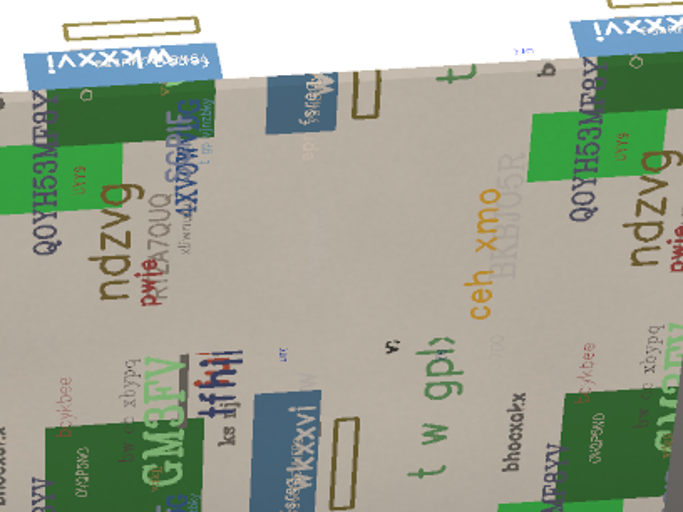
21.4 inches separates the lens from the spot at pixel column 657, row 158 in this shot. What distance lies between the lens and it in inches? 21.4 inches.
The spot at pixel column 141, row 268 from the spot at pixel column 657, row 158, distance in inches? 2.3 inches.
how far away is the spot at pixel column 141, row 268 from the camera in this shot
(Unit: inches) 21.4 inches.
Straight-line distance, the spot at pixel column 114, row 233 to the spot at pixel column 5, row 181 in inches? 0.6 inches.
